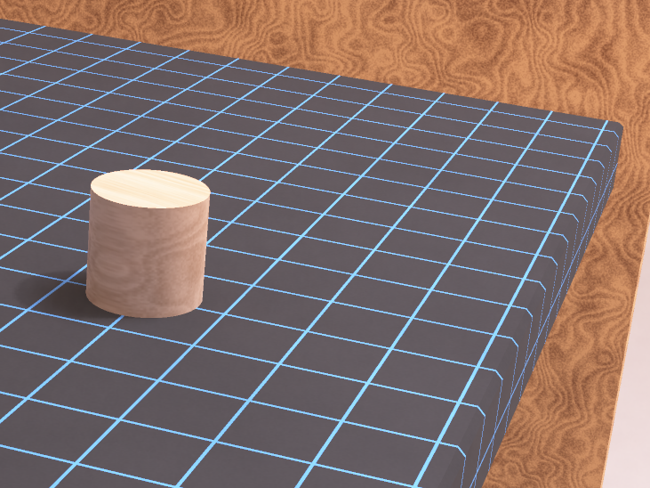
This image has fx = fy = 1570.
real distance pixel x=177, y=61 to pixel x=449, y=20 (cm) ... 17.7
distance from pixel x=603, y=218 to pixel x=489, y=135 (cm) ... 21
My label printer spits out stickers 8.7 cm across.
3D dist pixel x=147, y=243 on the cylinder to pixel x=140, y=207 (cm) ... 1
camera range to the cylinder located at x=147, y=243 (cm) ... 39.6
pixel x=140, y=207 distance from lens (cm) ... 39.3
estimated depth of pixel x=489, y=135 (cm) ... 59.7
